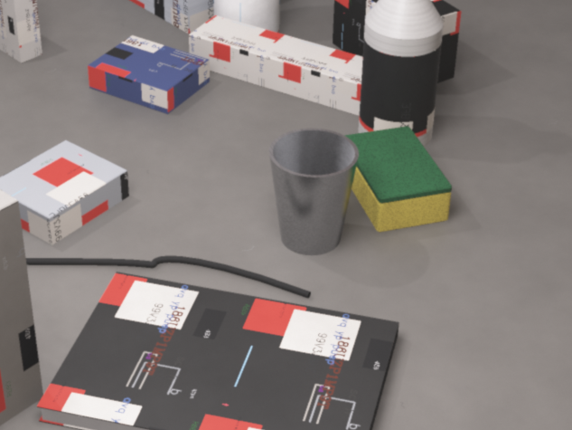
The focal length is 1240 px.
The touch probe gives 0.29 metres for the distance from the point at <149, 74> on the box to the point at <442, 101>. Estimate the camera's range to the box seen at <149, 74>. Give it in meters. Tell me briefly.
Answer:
The depth is 1.21 metres.
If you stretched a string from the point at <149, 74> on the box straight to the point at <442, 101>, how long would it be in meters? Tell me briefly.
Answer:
Straight line: 0.29 metres.
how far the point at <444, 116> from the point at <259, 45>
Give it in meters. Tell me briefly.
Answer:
I get 0.198 metres.
